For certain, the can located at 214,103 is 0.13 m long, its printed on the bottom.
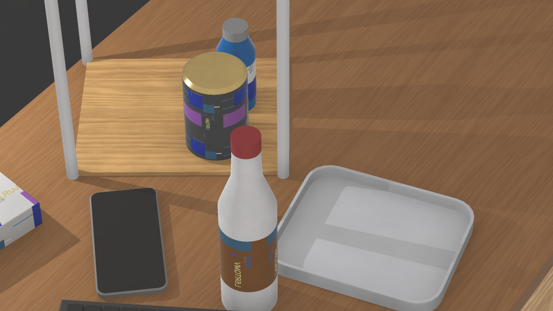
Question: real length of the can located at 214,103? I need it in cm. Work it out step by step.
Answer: Physical size ≈ 13.0 cm (from the question)
No estimate is needed, so the answer is 13.0 cm.
